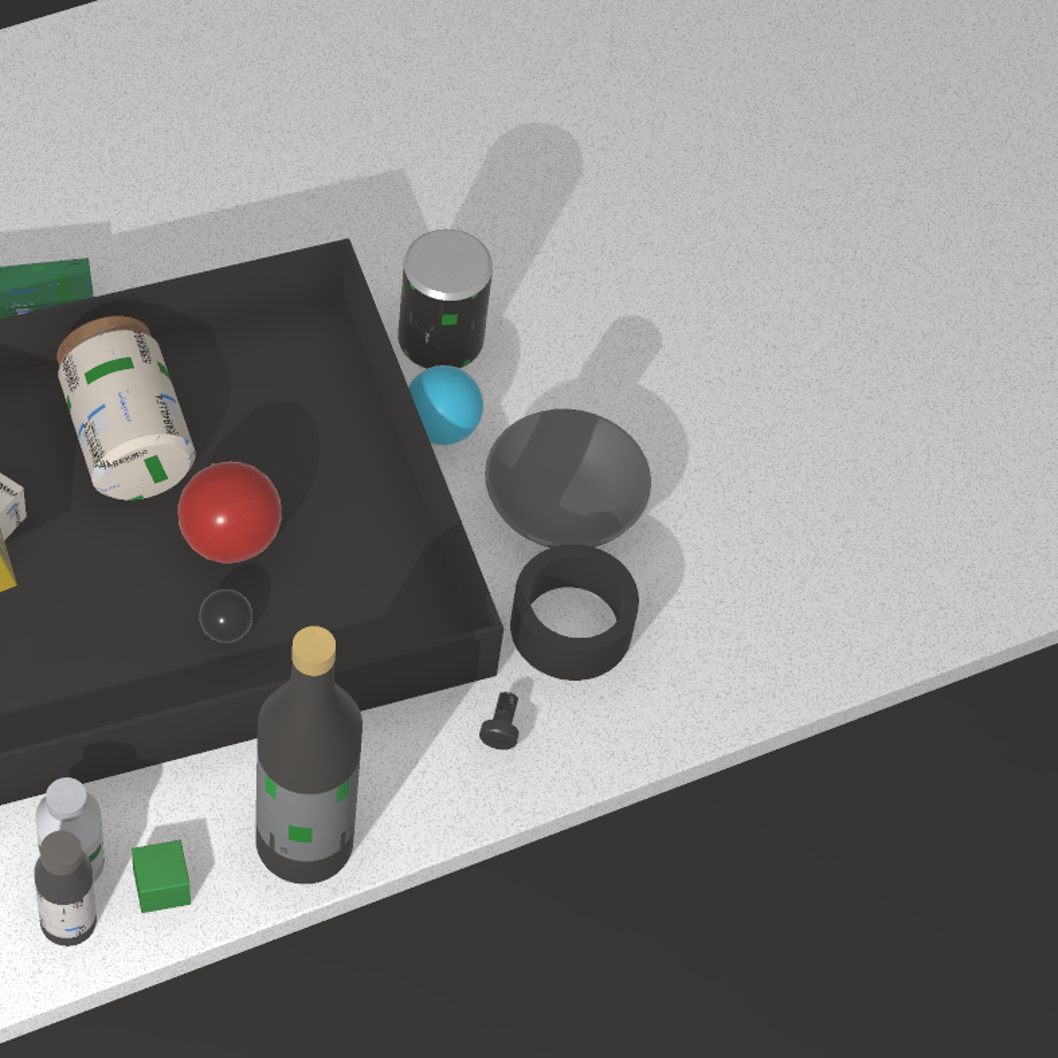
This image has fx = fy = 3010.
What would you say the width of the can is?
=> I'd estimate 0.2 feet.
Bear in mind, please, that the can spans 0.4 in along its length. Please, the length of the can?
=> 0.4 in can't be right. It looks like about 0.4 feet.
